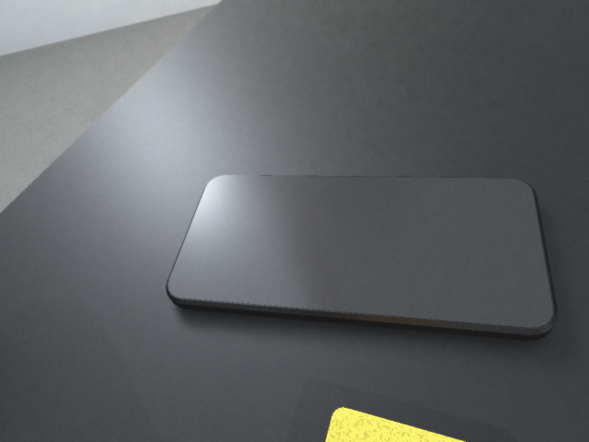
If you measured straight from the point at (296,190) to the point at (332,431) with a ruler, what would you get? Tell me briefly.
Straight line: 11.5 centimeters.
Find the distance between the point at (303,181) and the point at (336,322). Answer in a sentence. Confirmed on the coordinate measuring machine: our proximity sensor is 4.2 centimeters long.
The distance is about 7.4 centimeters.
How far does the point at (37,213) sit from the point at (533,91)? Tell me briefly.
roughly 28.1 centimeters
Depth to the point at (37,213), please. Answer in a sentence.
I'd estimate 25.2 centimeters.
